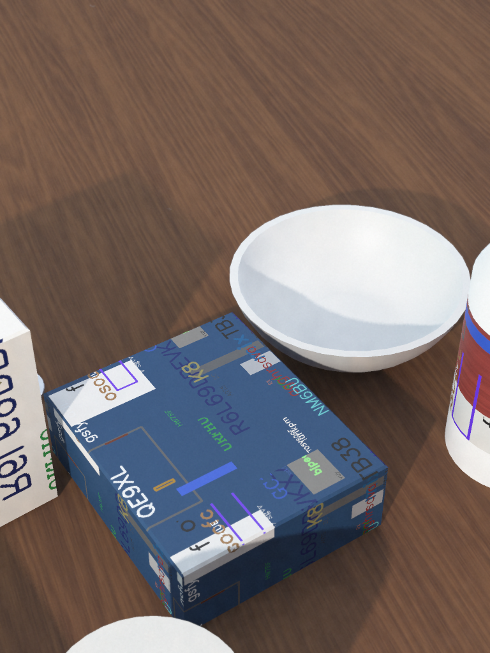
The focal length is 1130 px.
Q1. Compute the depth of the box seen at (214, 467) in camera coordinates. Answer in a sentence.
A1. In camera coordinates, the box seen at (214, 467) has a depth of 34 cm.

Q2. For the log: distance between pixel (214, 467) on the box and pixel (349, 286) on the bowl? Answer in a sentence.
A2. The distance from pixel (214, 467) on the box to pixel (349, 286) on the bowl is 12.8 cm.

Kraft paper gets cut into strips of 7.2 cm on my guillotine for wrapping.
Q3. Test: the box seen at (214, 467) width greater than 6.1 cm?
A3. Yes

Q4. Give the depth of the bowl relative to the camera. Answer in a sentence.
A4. The camera sees the bowl at a depth of 44.3 cm.

